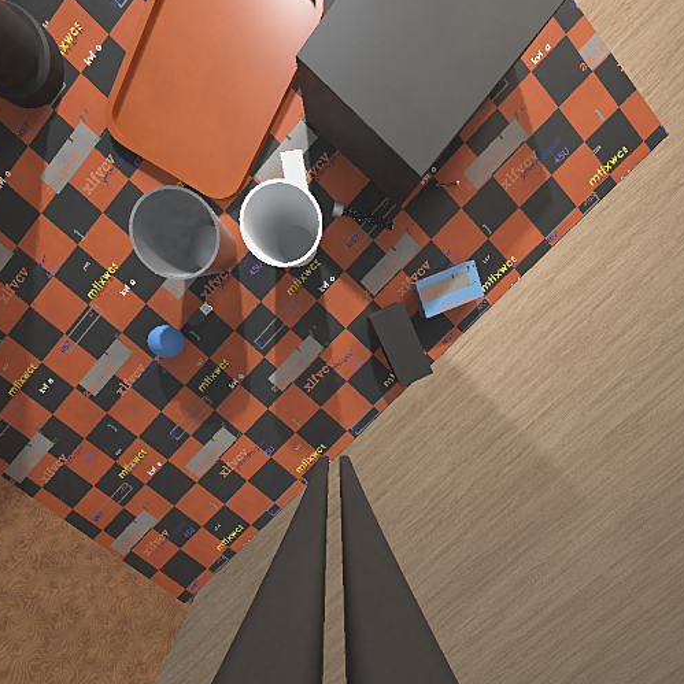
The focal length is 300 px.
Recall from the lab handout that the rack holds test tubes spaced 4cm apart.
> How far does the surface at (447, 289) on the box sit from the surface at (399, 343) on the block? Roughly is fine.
roughly 9cm
